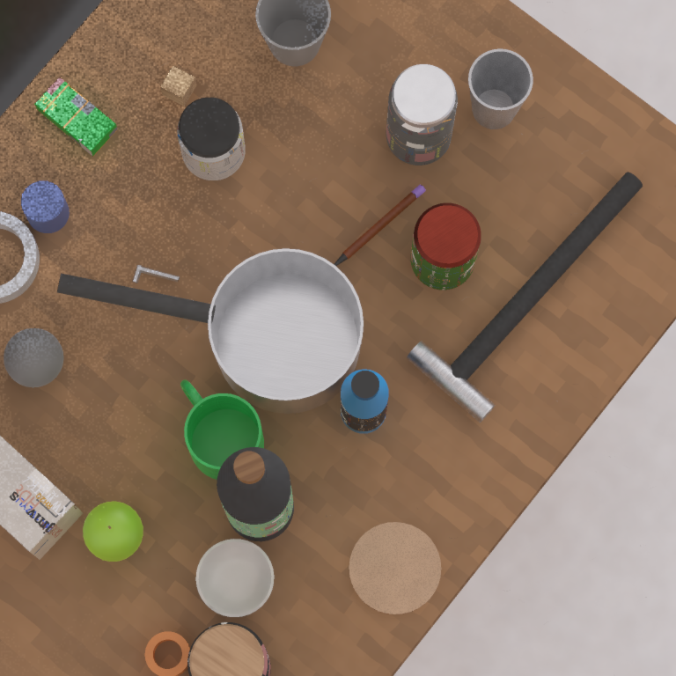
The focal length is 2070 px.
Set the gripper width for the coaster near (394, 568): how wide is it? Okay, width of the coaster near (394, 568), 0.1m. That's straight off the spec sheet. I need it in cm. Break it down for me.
Actual size ≈ 10.0 cm, as given
No estimate is needed, so the answer is 10.0 cm.
